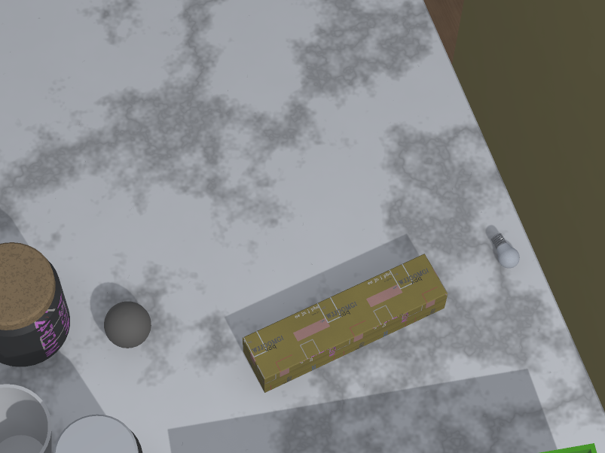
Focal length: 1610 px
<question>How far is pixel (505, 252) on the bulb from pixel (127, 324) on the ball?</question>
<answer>0.36 m</answer>
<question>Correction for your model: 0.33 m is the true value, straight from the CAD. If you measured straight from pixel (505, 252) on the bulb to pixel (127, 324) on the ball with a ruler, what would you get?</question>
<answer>0.33 m</answer>
